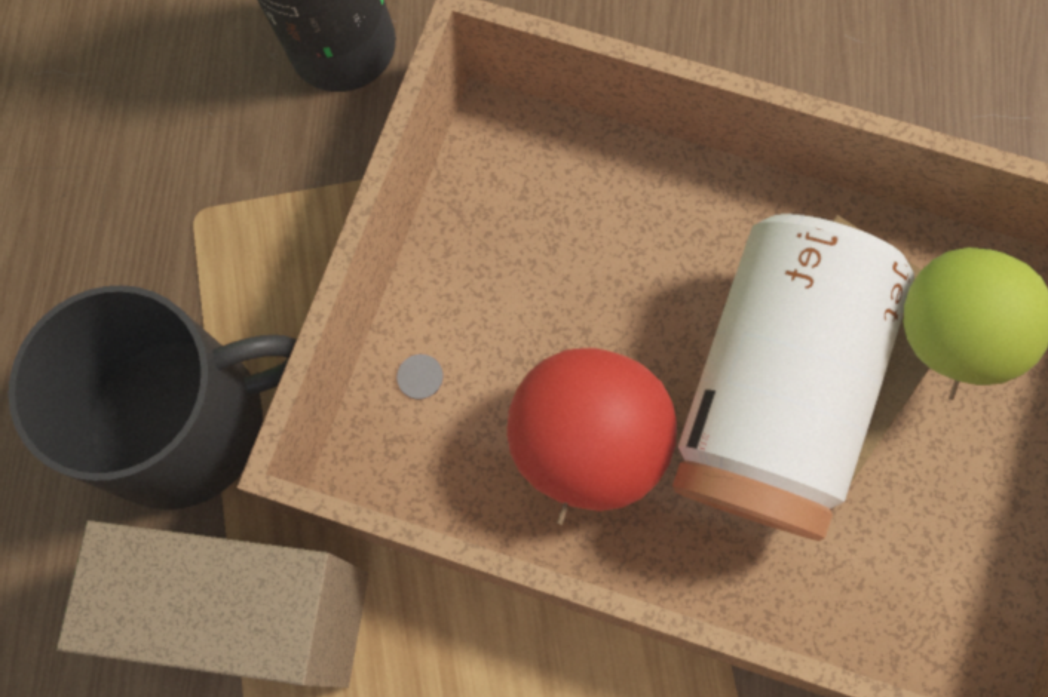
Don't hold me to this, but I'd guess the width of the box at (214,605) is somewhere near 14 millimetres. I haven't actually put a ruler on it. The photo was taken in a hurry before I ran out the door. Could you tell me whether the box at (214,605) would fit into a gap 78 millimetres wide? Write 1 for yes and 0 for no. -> 1
